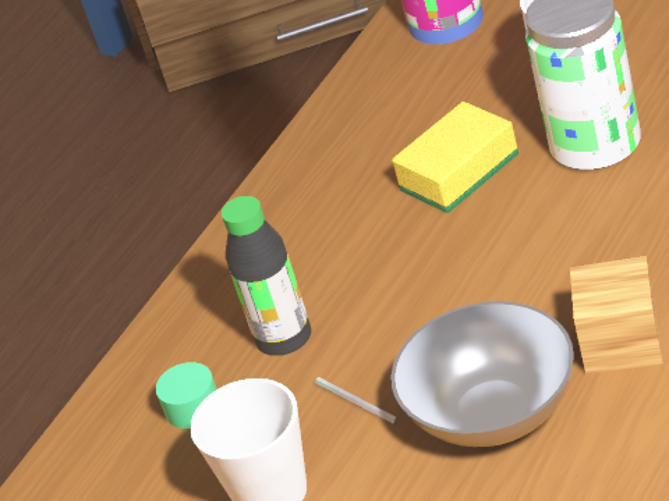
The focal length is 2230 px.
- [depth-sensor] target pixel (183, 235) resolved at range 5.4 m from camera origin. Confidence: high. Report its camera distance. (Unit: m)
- 5.4 m
